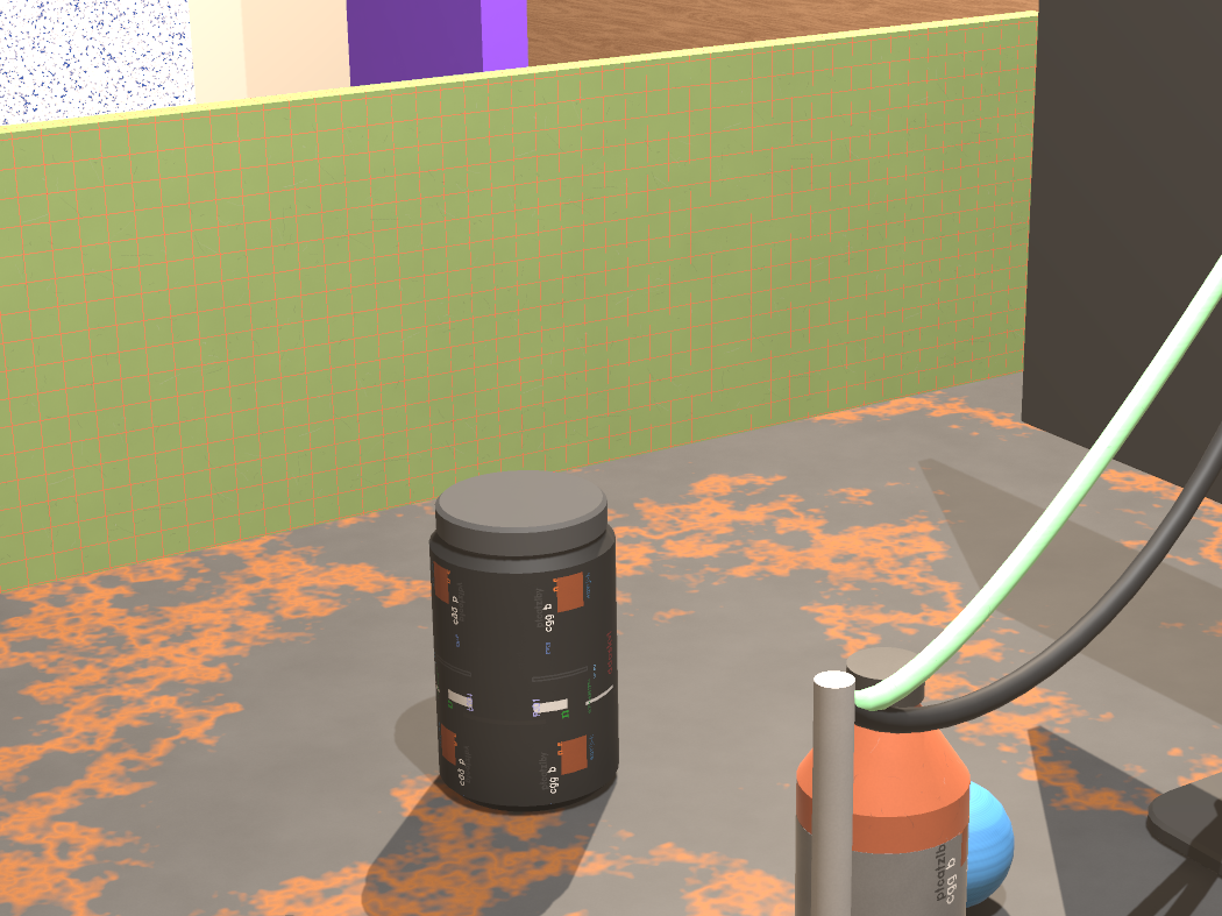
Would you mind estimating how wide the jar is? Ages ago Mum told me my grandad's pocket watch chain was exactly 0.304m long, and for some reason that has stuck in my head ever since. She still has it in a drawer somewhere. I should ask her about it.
Just about 0.083m.
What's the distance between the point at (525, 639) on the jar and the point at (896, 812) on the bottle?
My estimate is 0.256m.
